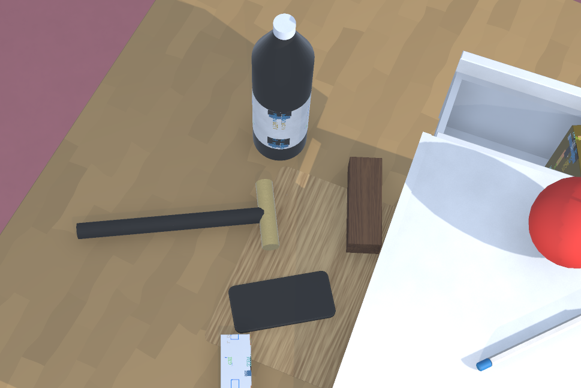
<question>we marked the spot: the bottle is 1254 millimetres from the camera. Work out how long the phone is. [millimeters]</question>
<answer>155</answer>
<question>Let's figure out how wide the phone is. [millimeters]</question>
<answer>74</answer>
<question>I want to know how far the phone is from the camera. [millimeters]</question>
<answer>1362</answer>
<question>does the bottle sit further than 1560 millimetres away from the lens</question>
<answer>no</answer>
